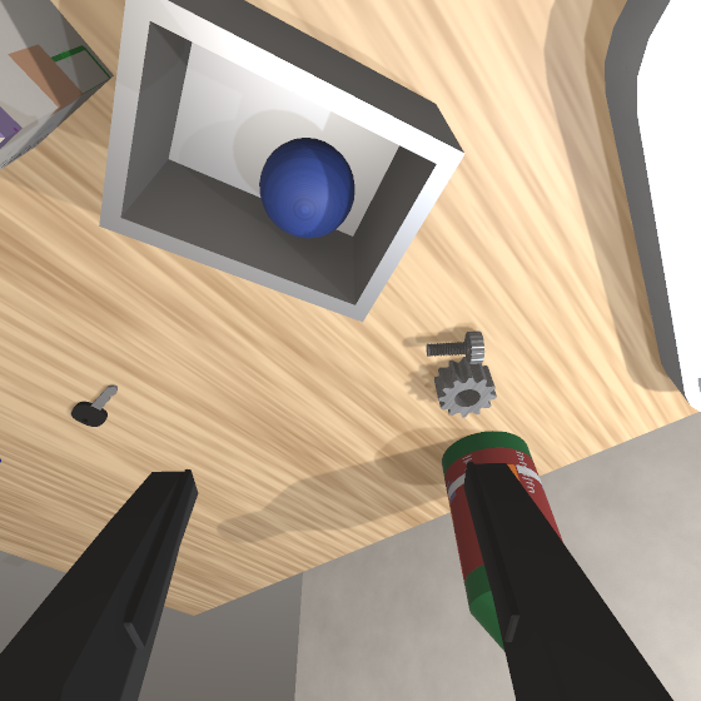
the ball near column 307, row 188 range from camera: 0.18 m
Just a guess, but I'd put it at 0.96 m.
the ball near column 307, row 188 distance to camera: 0.18 m
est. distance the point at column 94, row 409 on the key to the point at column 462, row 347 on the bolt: 0.25 m
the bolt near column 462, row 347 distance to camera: 0.27 m
